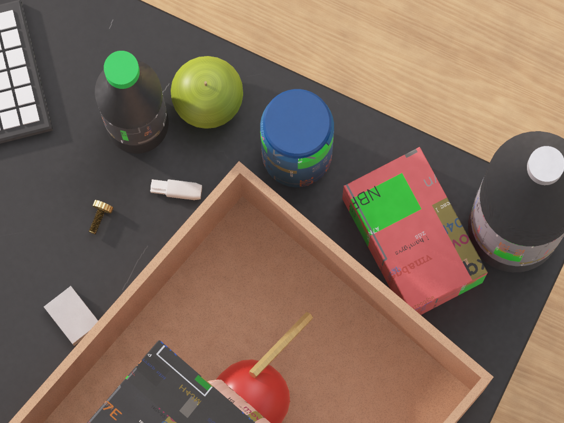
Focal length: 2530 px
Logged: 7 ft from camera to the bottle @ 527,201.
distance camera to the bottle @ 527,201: 7 ft
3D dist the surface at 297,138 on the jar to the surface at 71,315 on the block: 0.9 ft
